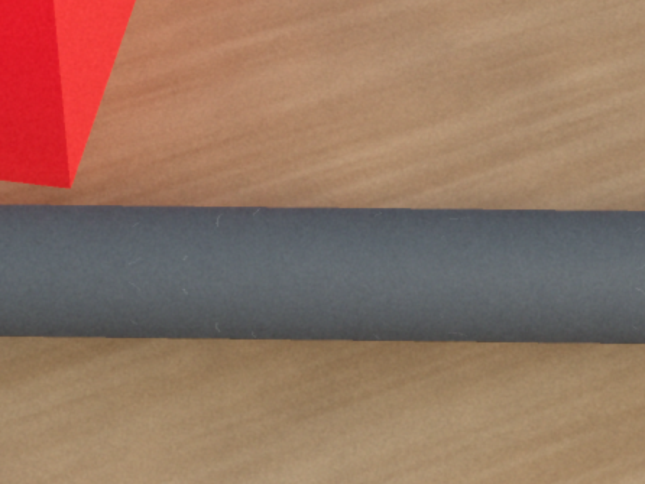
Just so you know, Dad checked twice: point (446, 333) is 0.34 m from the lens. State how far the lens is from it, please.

0.34 m

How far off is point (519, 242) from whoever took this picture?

0.336 m

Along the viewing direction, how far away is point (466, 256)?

0.335 m

